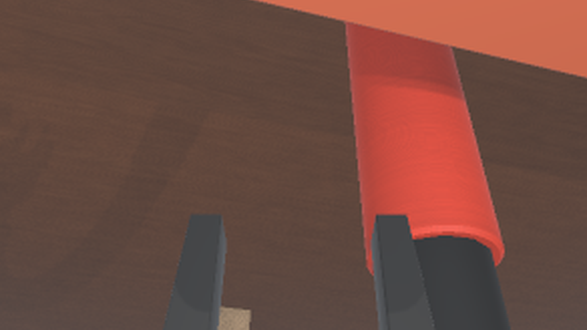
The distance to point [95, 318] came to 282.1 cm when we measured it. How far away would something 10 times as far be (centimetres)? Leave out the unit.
2821
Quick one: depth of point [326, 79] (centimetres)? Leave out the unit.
151.2
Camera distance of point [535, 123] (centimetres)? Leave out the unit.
165.8
